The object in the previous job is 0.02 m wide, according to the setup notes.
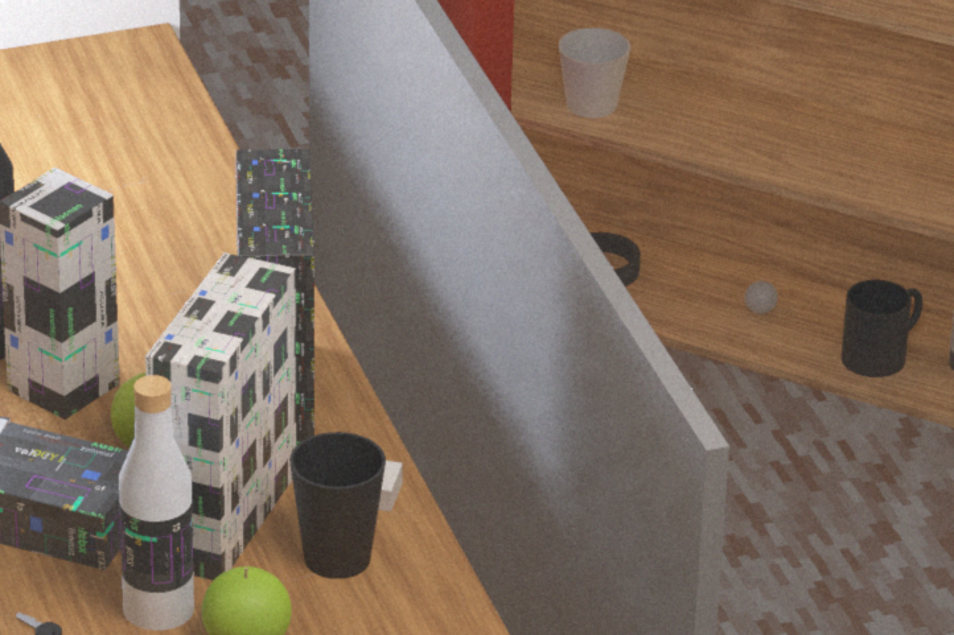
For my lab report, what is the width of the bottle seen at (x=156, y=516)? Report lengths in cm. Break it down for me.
Distance ≈ 364.0 cm
Opposite edges: (120, 504), (190, 501)
Apparent span = sqrt((190 - 120)^2 + (504 - 501)^2) = 70 px
Focal length ≈ 4410 px
Actual span = distance * apparent span / focal length = 364.0 * 70 / 4410 = 5.8 cm
